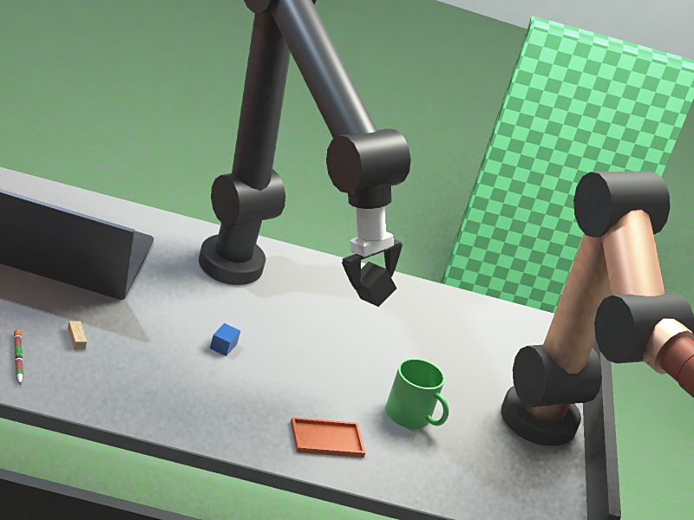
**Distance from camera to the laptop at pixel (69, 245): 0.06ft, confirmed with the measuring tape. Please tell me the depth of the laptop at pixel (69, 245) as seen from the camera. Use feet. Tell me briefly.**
About 9.5ft, going by the photo. Is 0.06ft a typo?

